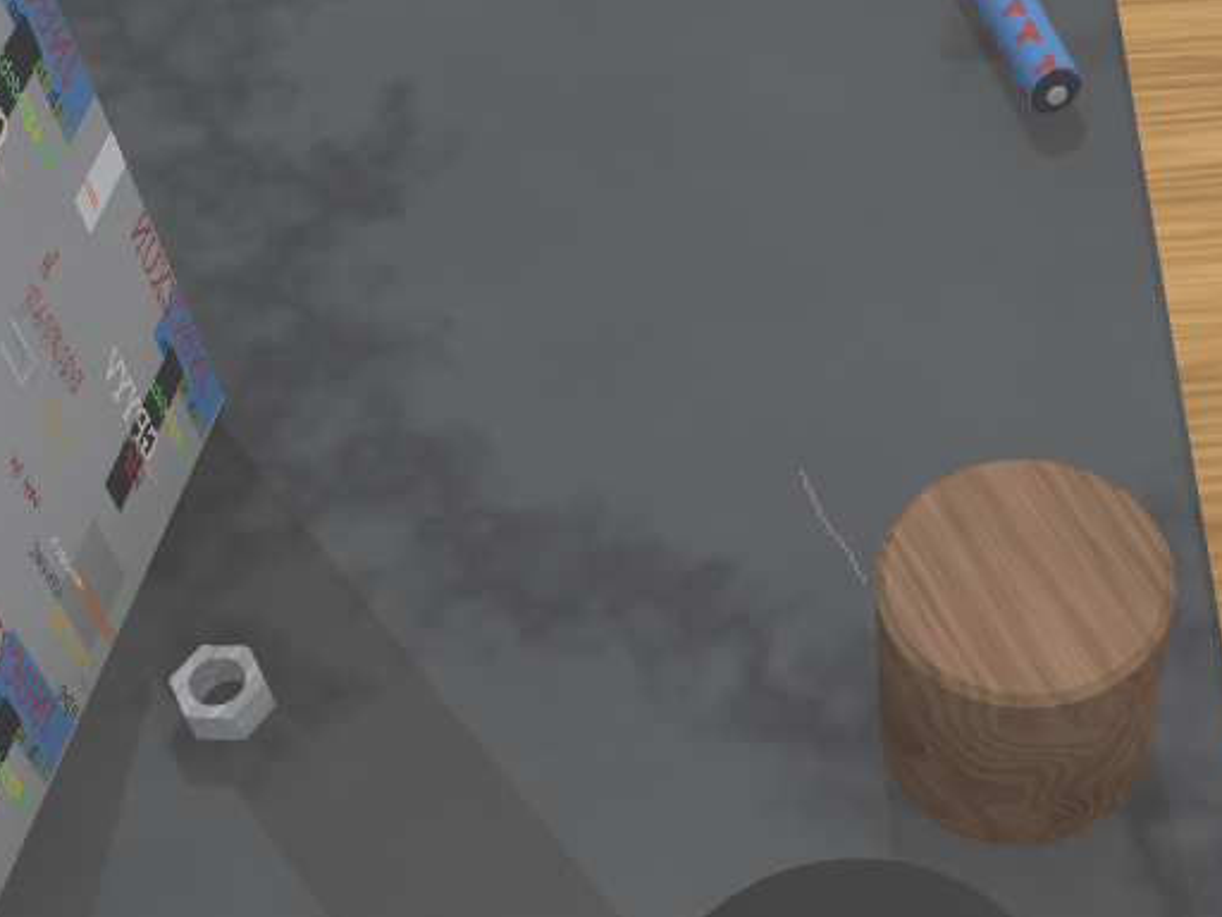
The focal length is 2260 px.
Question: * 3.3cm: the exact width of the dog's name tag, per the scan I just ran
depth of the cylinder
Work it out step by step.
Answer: Physical size ≈ 3.8 cm
Opposite edges: (879, 651), (1163, 651)
Size in the image = 1163 - 879 = 284 px
Distance from the camera = focal length * physical size / size in the image = 2260 * 3.8 / 284 = 30.2 cm
